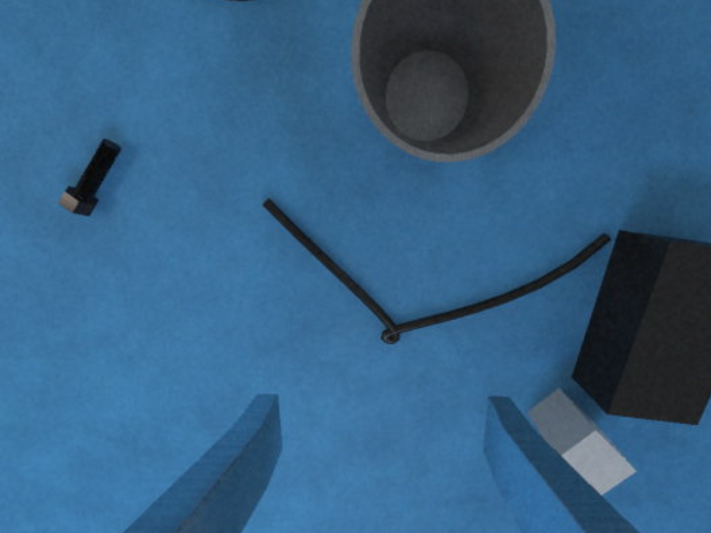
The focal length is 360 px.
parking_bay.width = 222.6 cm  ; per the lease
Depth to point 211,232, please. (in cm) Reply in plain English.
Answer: Roughly 23.5 cm.
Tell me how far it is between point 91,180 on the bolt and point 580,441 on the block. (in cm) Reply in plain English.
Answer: About 33 cm.
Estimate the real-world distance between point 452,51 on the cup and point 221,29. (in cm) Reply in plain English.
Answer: 12.7 cm or so.
